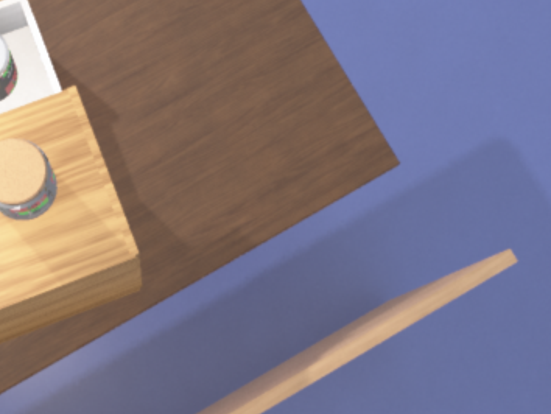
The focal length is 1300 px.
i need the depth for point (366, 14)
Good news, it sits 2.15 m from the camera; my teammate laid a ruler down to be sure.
2.15 m
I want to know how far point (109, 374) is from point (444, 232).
Approx. 0.58 m
